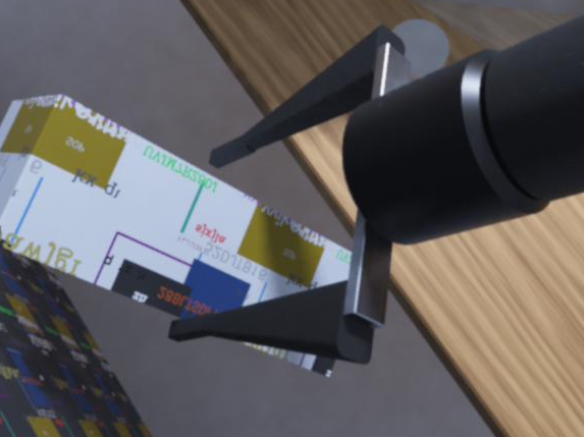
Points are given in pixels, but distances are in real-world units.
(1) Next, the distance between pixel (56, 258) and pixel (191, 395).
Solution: 938 mm
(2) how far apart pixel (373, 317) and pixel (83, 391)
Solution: 735 mm
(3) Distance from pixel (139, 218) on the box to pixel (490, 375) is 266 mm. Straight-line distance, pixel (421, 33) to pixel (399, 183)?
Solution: 305 mm
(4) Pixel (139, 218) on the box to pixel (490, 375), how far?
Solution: 266 mm
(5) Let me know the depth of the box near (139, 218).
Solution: 336 mm
